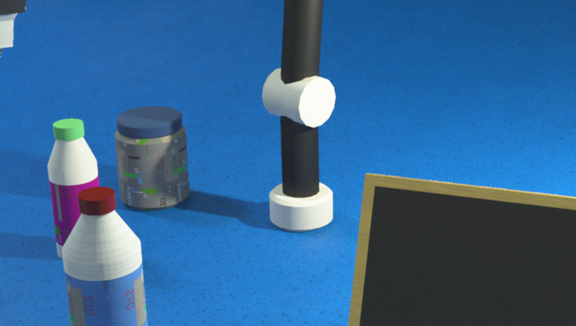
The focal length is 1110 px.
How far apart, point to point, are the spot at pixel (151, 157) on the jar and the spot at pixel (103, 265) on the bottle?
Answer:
348 mm
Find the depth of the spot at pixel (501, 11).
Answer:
2093 mm
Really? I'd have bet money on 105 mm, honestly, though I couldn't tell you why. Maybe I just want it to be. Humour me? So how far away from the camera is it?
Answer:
2093 mm
